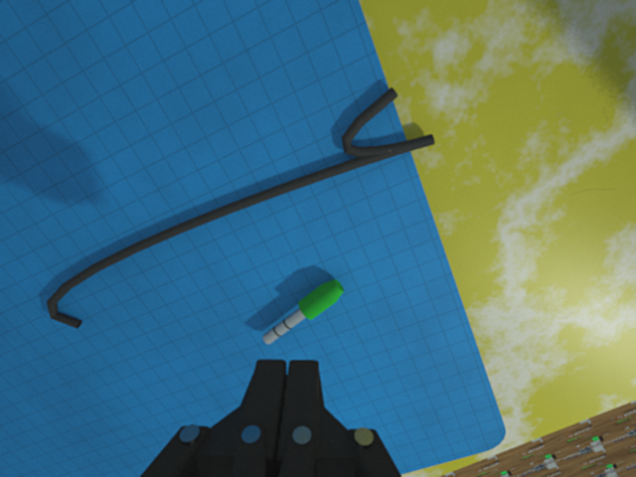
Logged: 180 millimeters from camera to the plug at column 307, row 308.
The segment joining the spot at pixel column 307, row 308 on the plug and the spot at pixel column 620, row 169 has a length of 176 millimeters.
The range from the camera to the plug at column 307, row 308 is 180 millimeters.
